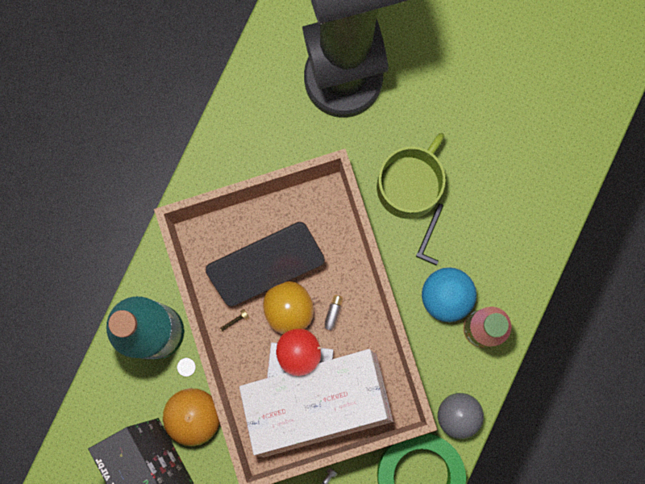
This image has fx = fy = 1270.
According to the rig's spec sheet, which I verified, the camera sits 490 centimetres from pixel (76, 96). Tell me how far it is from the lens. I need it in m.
4.9 m.
